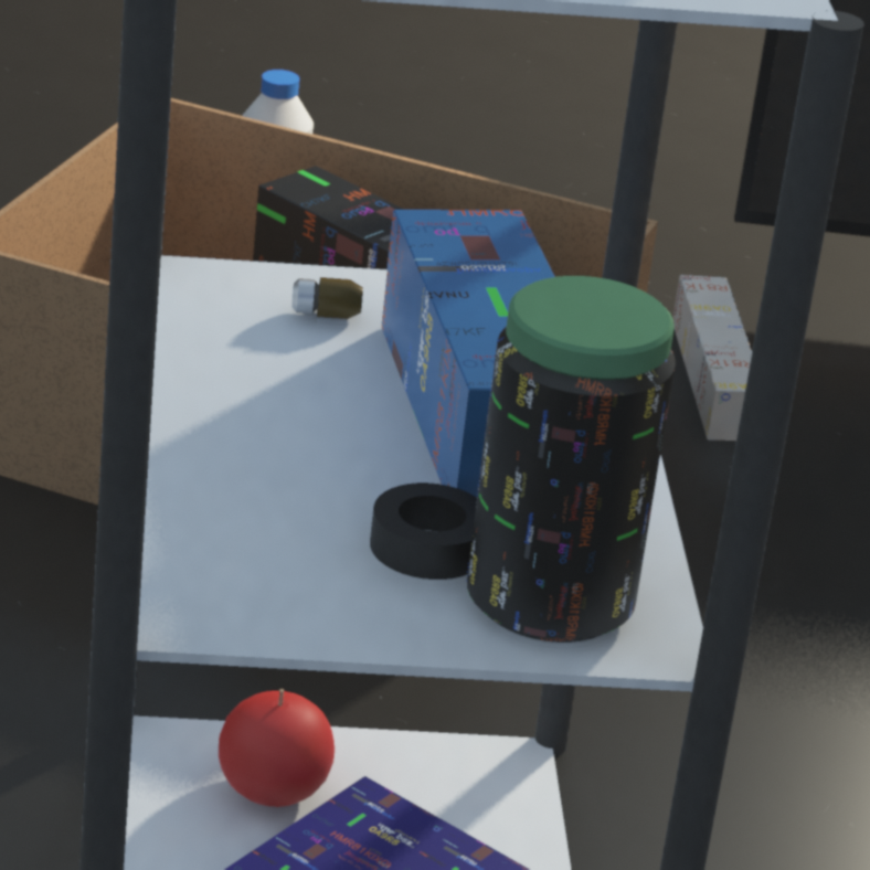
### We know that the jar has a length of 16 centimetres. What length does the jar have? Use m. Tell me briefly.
Along its longest axis, the jar measures 0.16 m.

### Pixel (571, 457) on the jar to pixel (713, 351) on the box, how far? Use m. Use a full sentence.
Taking depth into account, pixel (571, 457) on the jar and pixel (713, 351) on the box are 0.91 m apart.

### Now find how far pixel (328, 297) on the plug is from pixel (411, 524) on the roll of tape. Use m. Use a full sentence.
Taking depth into account, pixel (411, 524) on the roll of tape and pixel (328, 297) on the plug are 0.2 m apart.

